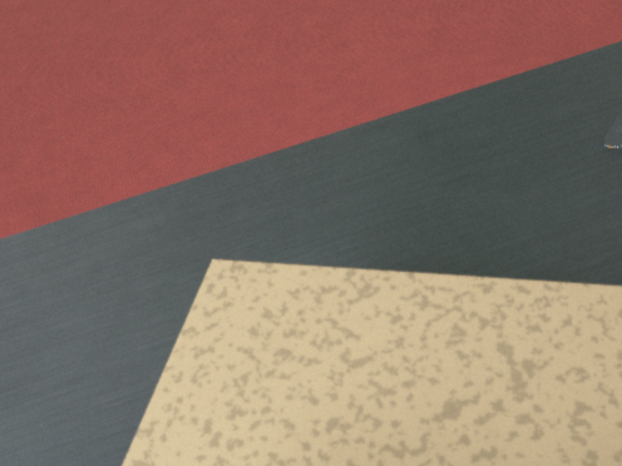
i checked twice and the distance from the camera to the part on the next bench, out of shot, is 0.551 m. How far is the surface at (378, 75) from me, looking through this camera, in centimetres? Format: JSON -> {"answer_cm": 184.9}
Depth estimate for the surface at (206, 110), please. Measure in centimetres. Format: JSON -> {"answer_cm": 187.2}
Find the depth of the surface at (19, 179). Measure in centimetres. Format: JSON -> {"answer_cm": 178.6}
